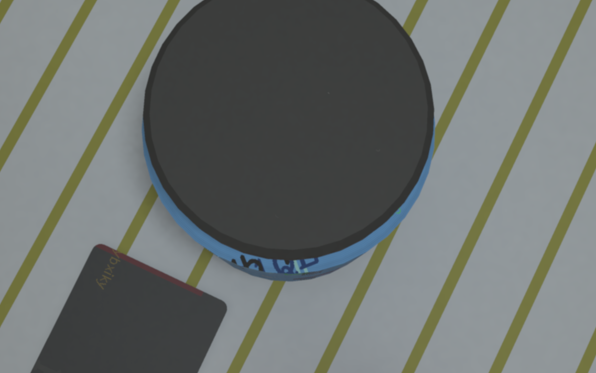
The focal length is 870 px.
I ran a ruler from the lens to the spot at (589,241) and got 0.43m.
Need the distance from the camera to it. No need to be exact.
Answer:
0.43m.
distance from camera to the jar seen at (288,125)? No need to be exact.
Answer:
0.3m.
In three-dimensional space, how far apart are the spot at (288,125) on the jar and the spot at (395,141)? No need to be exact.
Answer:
0.04m.
